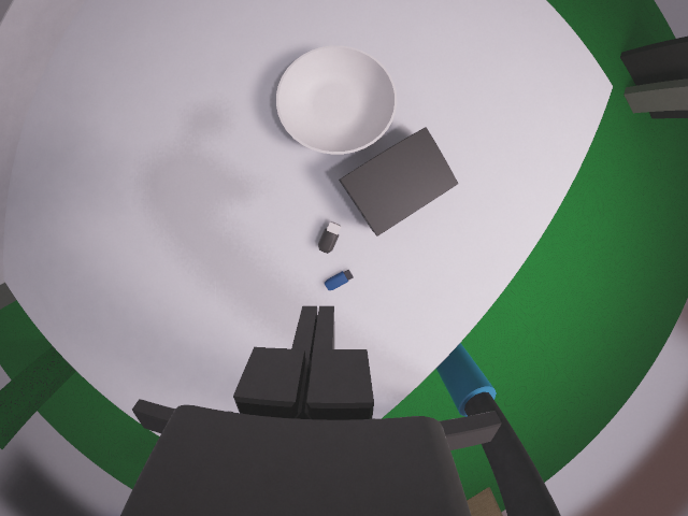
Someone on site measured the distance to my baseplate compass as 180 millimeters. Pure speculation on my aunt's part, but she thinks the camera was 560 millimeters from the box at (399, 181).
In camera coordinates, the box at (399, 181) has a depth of 307 millimeters.
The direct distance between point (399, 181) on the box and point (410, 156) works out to 33 millimeters.
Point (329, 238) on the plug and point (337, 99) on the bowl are 190 millimeters apart.
